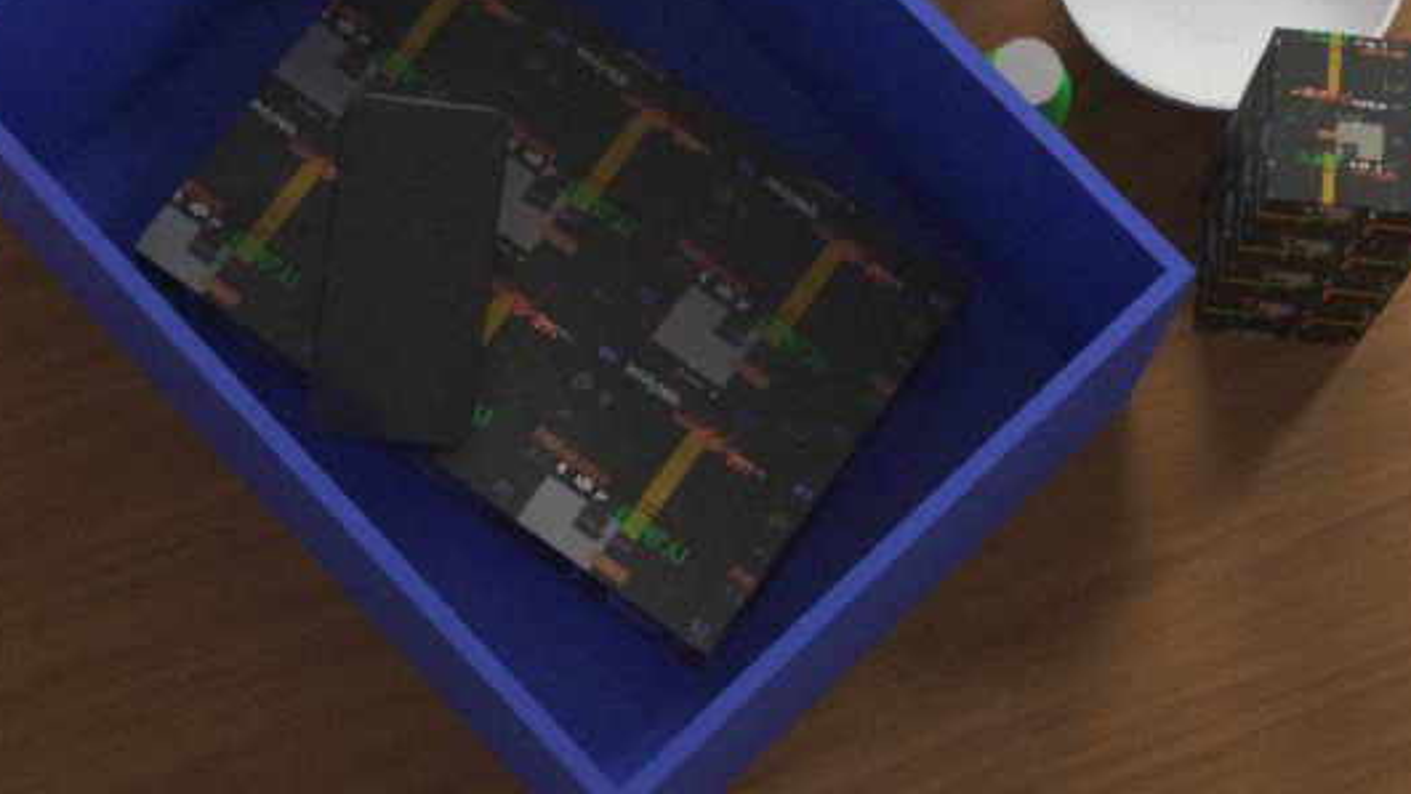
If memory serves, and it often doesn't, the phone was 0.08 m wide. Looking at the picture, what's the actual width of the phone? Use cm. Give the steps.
Depth ≈ 160.2 cm
Edge pixels: (327, 261), (488, 282)
Apparent size = √((488 - 327)² + (282 - 261)²) = 162 px
Focal length ≈ 3910 px
Actual size = depth × apparent size / focal length = 160.2 × 162 / 3910 = 6.6 cm
